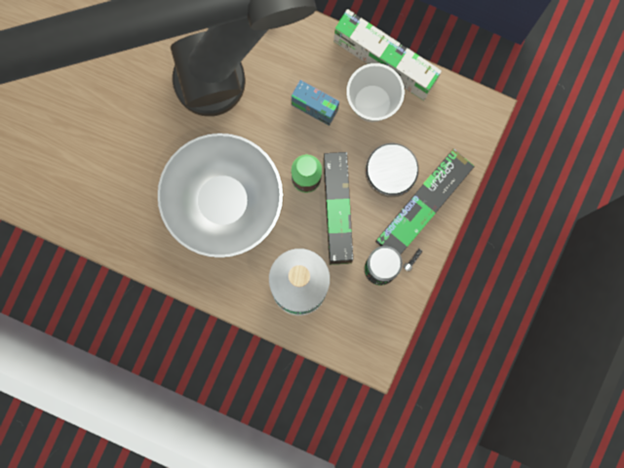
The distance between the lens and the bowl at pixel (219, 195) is 237 cm.
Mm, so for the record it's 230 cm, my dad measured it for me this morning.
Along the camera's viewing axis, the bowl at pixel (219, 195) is 230 cm out.
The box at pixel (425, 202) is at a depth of 227 cm.
